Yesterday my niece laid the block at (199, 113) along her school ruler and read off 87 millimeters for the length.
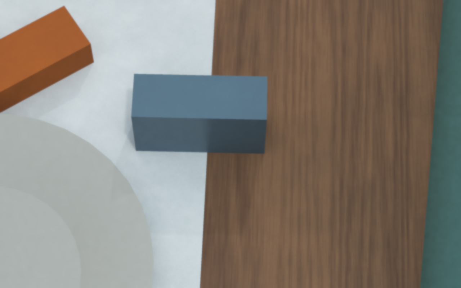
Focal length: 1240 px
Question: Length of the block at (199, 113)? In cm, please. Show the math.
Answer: Real size = 8.7 cm (from the question)
Answer: 8.7 cm
